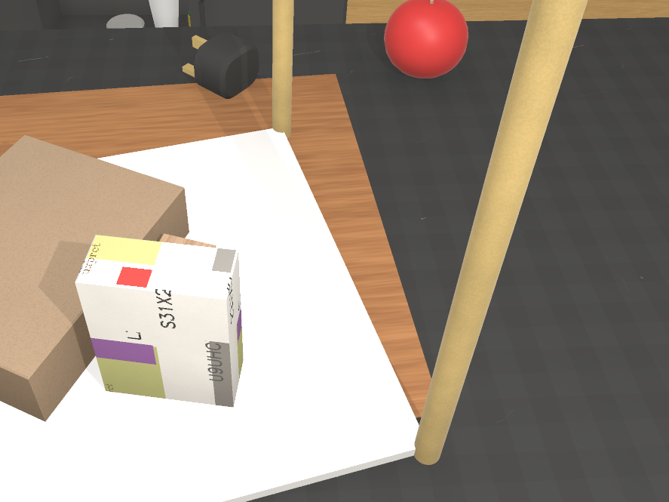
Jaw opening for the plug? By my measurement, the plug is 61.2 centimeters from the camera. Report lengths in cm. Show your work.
Depth = 61.2 cm (as stated)
Edge pixels: (197, 50), (255, 79)
Apparent size = sqrt((255 - 197)**2 + (79 - 50)**2) = 65 px
Focal length ~ 750 px
Real size = depth * apparent size / focal length = 61.2 * 65 / 750 = 5.3 cm
